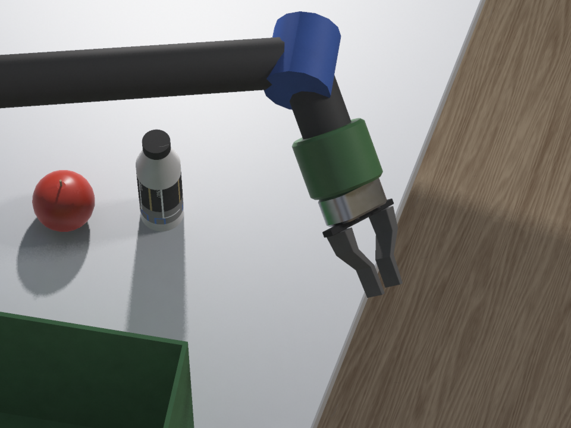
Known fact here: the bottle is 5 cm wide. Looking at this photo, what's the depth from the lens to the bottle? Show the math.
True size ≈ 5.0 cm (your figure)
Edges: (137, 182), (181, 178)
Size in pixels = √((181 − 137)² + (182 − 178)²) = 44 px
Focal length ≈ 2210 px
Distance = focal length × true size / size in pixels = 2210 × 5.0 / 44 = 251.1 cm
